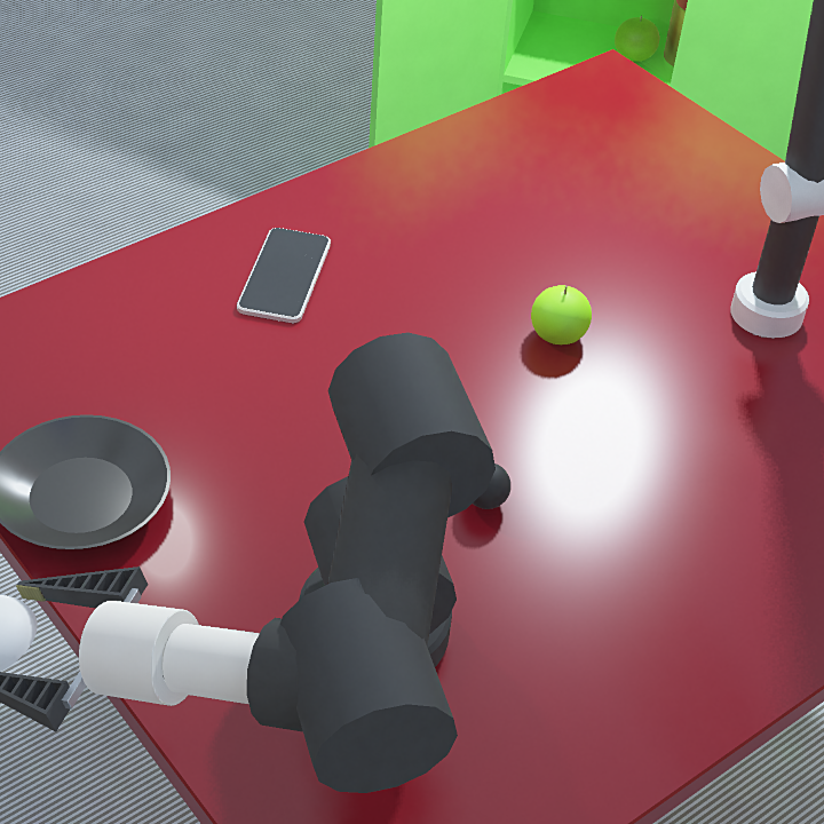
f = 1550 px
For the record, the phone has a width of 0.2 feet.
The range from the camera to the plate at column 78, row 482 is 4.1 feet.
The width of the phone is 0.2 feet.
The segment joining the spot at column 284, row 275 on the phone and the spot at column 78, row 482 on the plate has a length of 1 foot.
